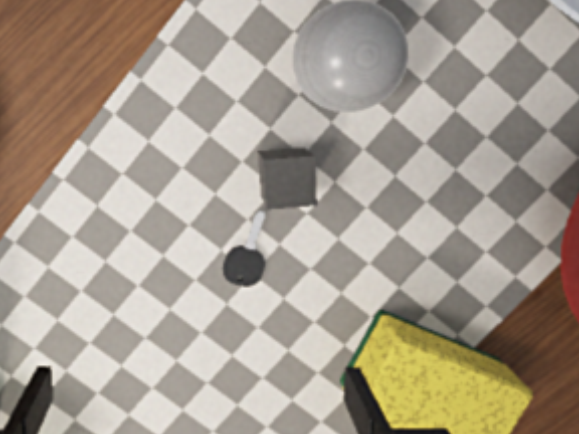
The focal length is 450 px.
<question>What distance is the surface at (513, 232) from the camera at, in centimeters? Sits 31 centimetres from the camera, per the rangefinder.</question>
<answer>31</answer>
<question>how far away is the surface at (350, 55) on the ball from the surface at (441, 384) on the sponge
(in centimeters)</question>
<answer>19</answer>
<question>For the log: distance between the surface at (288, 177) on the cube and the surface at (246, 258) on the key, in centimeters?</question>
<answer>6</answer>
